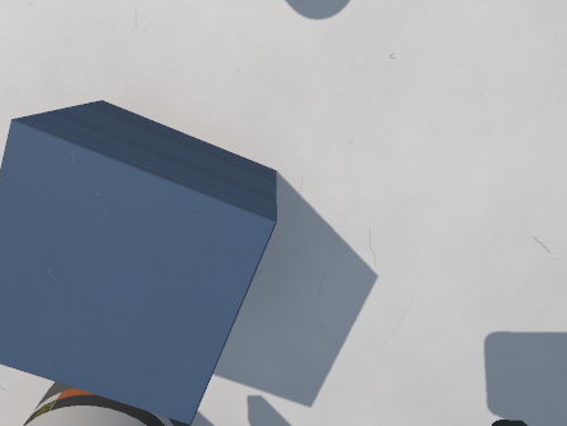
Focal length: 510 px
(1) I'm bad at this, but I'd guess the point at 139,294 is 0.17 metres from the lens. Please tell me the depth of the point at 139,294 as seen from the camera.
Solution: 0.114 metres
